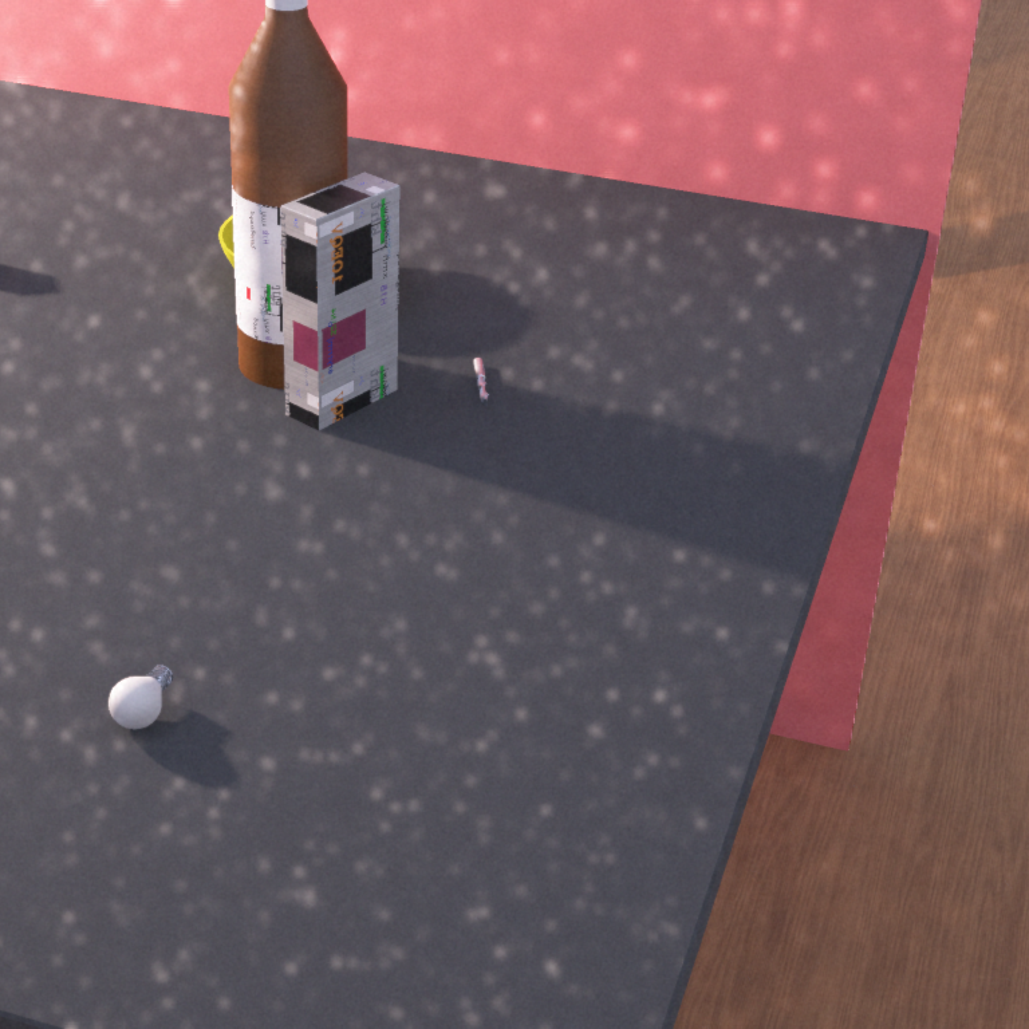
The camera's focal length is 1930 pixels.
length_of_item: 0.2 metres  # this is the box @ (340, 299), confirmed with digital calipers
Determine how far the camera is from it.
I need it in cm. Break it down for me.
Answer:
Physical span ≈ 20.0 cm (as stated)
Opposite edges: (340, 182), (340, 418)
Apparent span = 418 - 182 = 236 px
Depth = focal length × physical span / apparent span = 1930 × 20.0 / 236 = 163.6 cm
